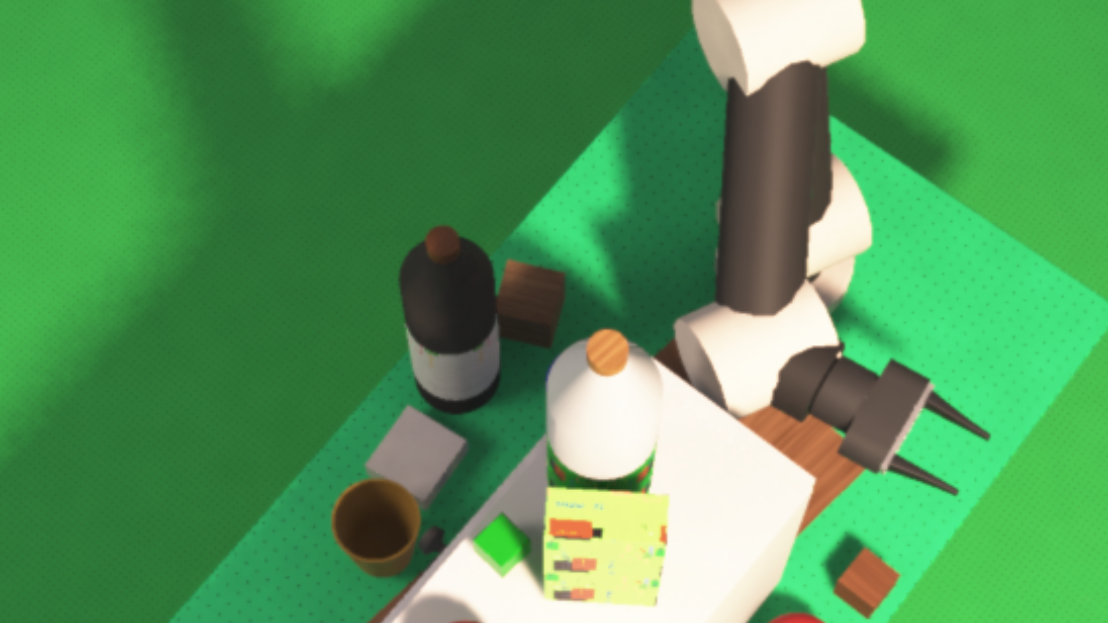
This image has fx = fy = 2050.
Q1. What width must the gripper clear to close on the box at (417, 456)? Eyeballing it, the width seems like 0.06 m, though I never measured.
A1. approx. 0.07 m

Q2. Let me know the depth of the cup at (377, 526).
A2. approx. 2.04 m

